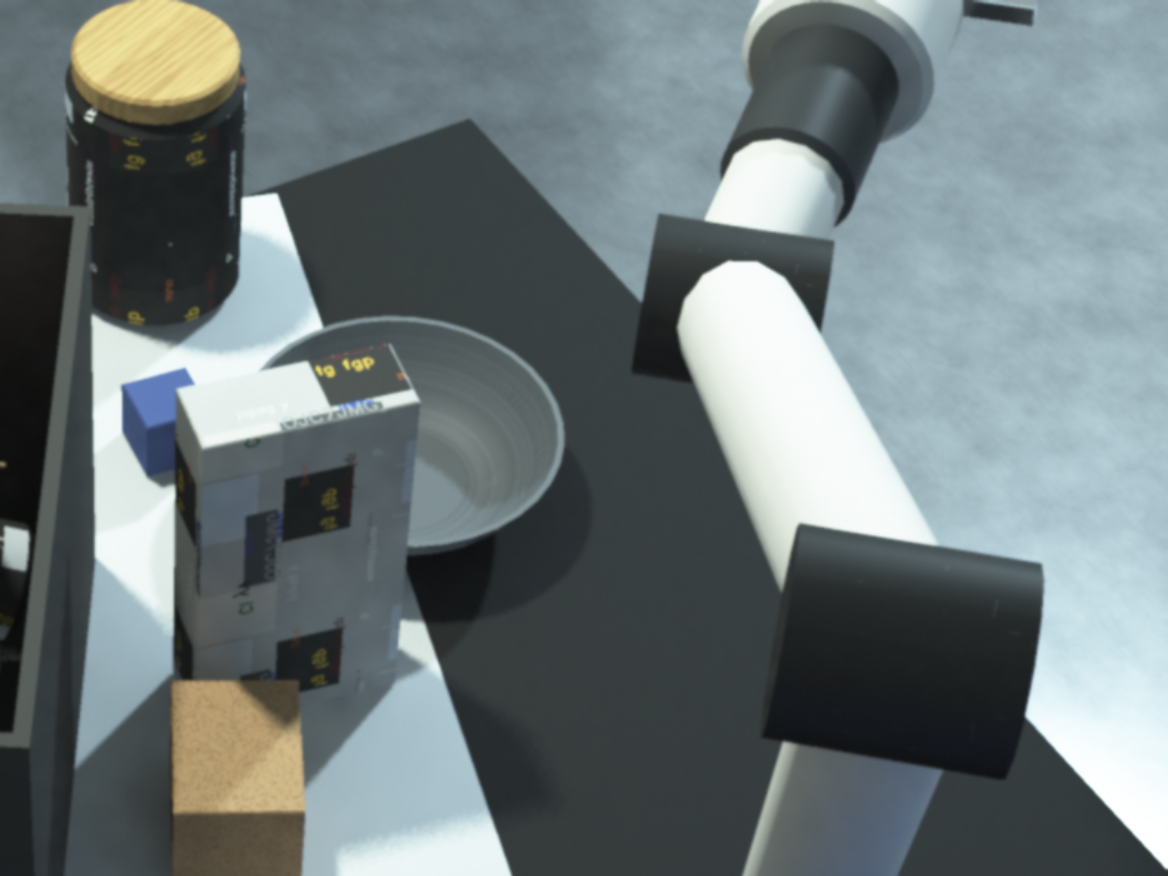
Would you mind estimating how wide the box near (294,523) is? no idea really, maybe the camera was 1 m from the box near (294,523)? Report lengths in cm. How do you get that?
Distance from the camera ≈ 138.6 cm
Endpoints: (175, 522), (408, 525)
Apparent size = √((408 - 175)² + (525 - 522)²) = 233 px
Focal length ≈ 3190 px
Actual size = distance from the camera · apparent size / focal length = 138.6 · 233 / 3190 = 10.1 cm
